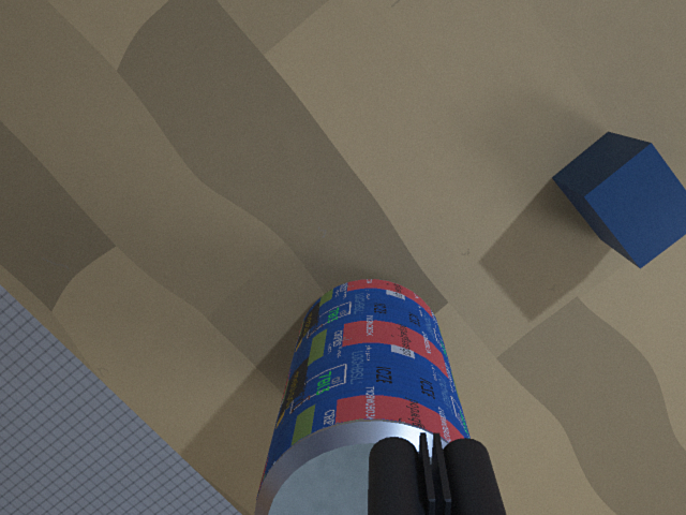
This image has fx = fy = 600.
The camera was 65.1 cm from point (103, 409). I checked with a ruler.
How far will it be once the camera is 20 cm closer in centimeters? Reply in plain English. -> That would be 45.1 cm.
